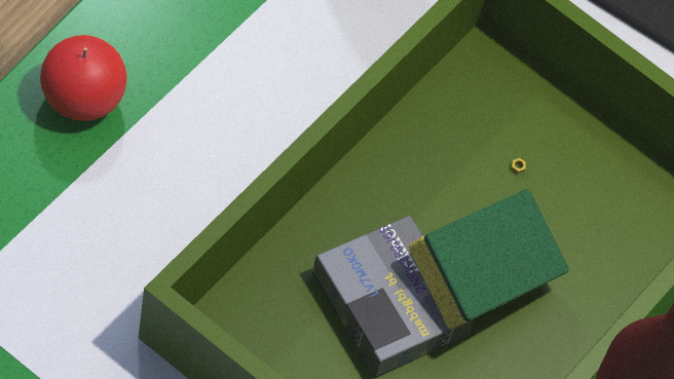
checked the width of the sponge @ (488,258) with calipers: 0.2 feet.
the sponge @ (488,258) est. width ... 0.2 feet
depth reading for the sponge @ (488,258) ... 5.6 feet
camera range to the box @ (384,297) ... 5.6 feet
